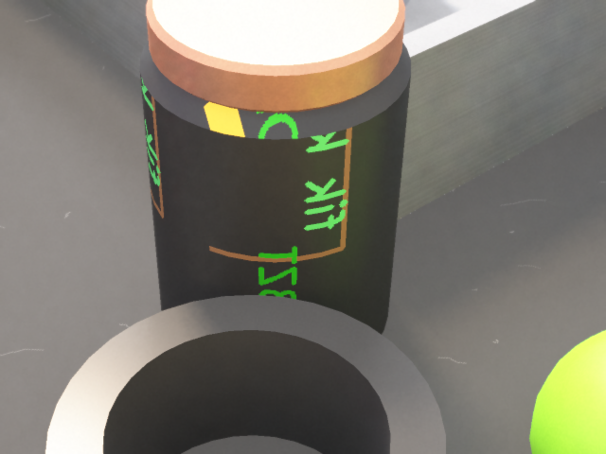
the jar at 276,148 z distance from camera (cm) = 30.3
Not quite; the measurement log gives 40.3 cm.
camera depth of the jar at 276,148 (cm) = 40.3
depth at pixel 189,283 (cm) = 46.4
